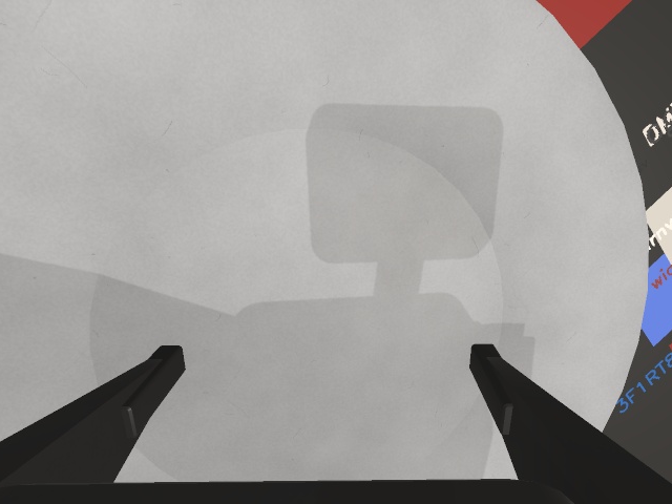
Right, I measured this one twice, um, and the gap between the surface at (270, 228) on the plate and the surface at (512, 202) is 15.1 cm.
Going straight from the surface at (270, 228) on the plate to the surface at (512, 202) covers 15.1 cm.
